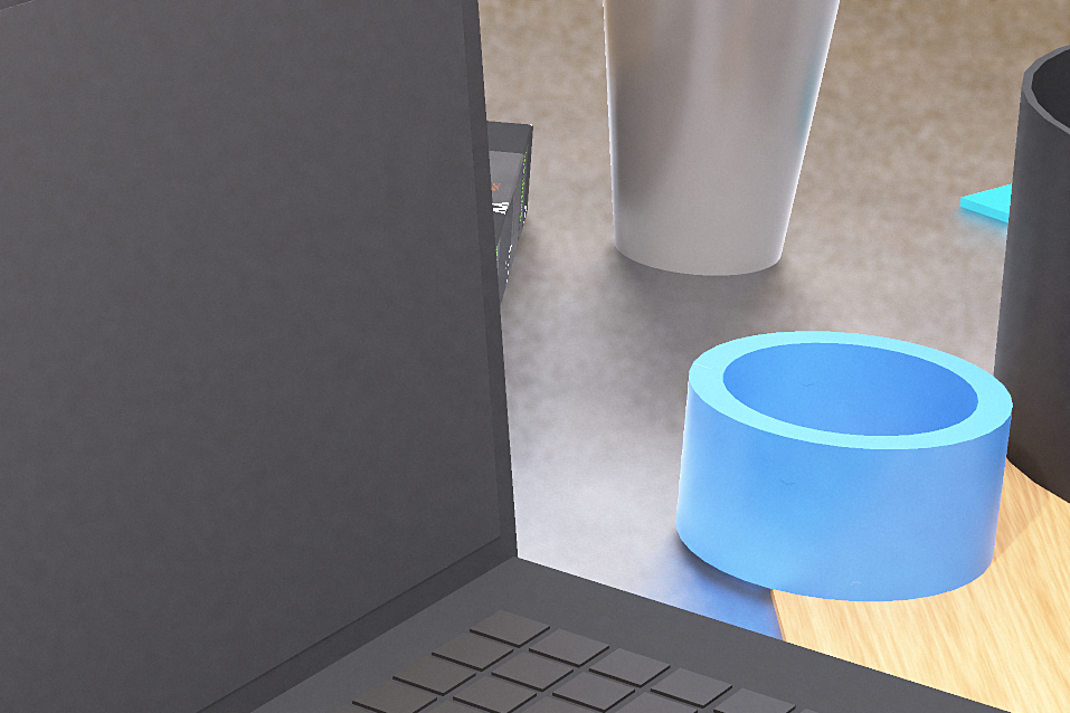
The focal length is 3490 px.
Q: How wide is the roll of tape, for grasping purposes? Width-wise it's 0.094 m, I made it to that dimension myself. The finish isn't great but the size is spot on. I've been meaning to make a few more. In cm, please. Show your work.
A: Actual size = 9.4 cm (from the question)
No estimate is needed, so the answer is 9.4 cm.
